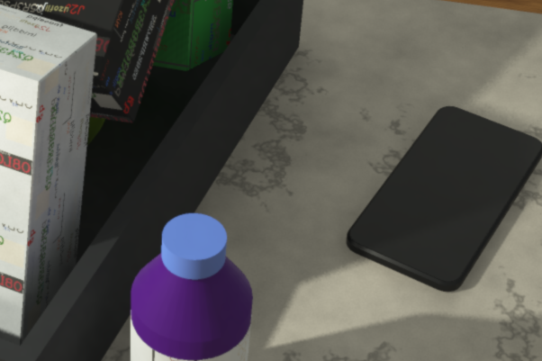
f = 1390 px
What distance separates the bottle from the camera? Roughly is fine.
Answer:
65 cm
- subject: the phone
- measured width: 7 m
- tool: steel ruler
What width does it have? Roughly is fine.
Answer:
It looks closer to 7 cm, so I'd double-check that 7 m.
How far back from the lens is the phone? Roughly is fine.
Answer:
85 cm
